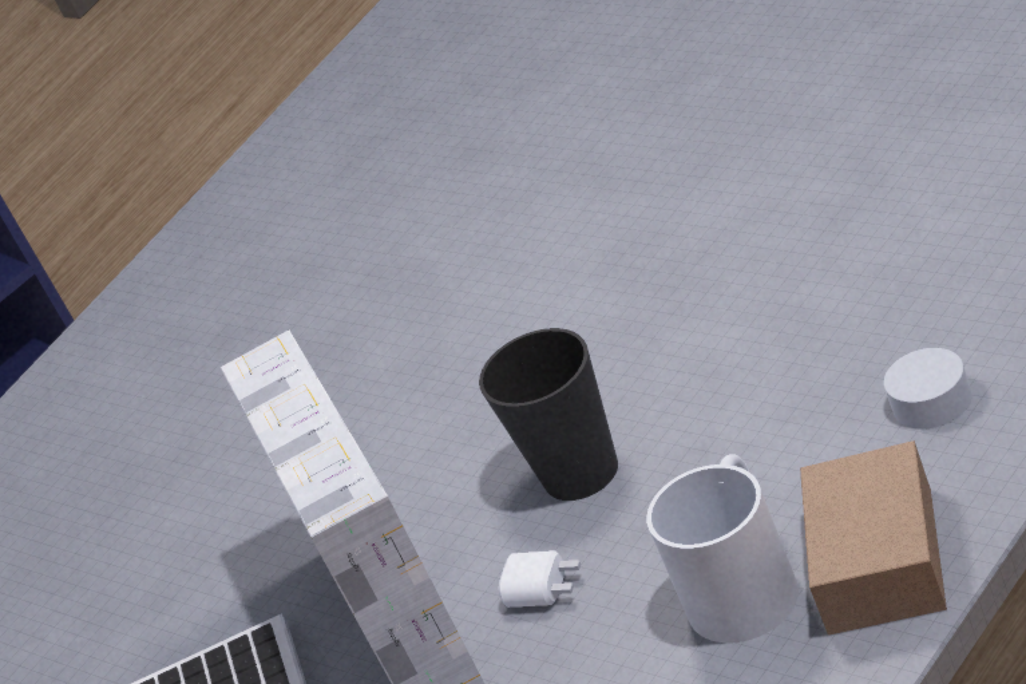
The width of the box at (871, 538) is 0.08m.
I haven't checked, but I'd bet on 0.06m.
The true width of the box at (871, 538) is 0.08m.
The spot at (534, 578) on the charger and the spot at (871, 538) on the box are 0.24m apart.
